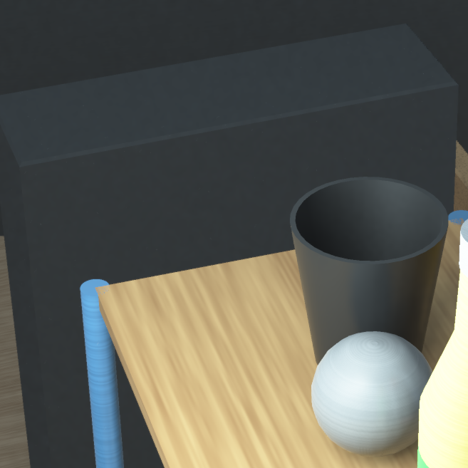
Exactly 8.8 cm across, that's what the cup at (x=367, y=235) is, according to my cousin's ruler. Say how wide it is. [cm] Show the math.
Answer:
True size = 8.8 cm (from the question)
There's nothing to calculate: the width is 8.8 cm.
